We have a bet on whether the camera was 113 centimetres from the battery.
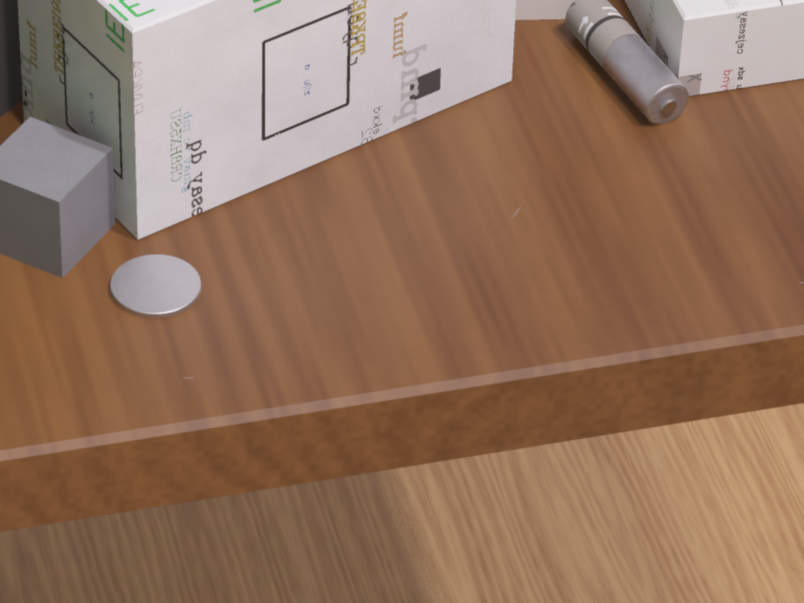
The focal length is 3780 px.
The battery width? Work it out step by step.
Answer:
Distance ≈ 110.9 cm
Edges: (608, 74), (644, 42)
Size in pixels = √((644 − 608)² + (74 − 42)²) = 48 px
Real size = distance × size in pixels / focal length = 110.9 × 48 / 3780 = 1.4 cm
